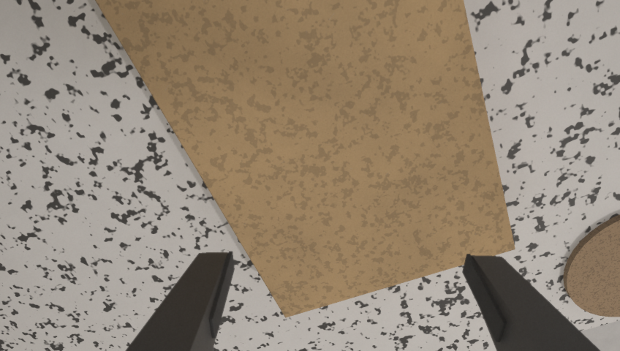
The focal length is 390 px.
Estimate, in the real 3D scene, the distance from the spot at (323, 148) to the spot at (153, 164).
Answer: Roughly 101 millimetres.
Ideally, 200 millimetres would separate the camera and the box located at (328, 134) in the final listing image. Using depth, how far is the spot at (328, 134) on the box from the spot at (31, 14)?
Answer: Roughly 151 millimetres.
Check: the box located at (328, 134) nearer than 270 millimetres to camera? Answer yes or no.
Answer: Yes.
